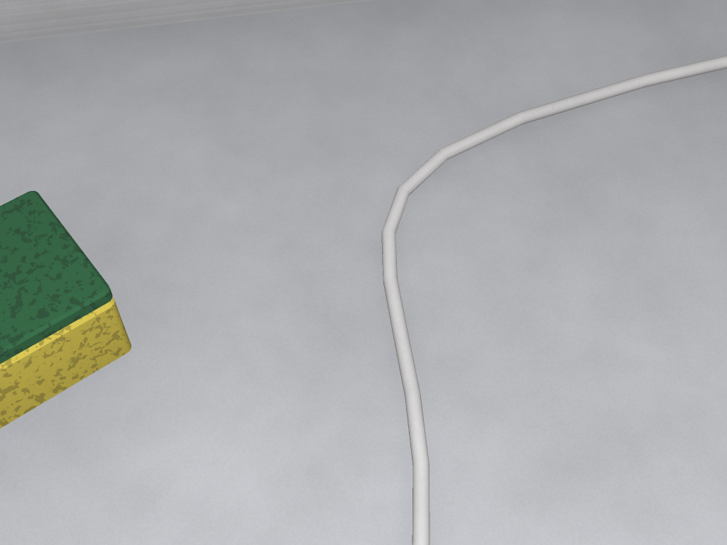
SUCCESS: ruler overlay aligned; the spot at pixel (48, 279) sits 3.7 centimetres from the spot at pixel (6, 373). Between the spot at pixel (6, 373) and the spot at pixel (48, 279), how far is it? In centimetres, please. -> 3.7 centimetres
